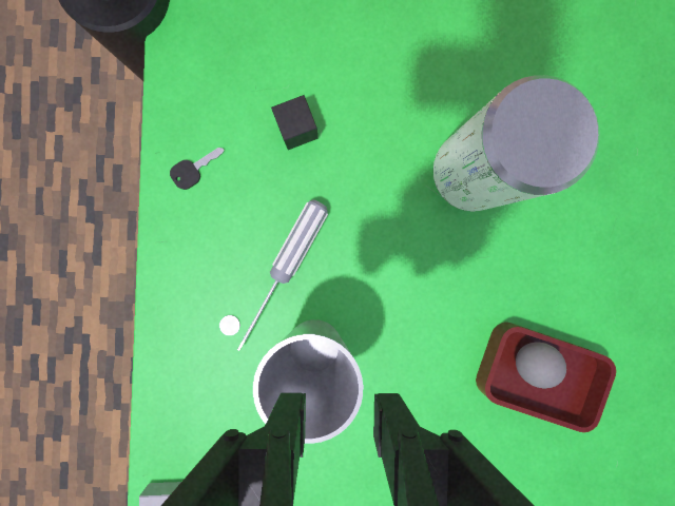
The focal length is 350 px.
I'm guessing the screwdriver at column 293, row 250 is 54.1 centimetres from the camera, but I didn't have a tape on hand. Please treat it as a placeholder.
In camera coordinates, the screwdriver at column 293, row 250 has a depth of 29.9 centimetres.
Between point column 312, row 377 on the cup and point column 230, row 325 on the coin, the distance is 8.8 centimetres.
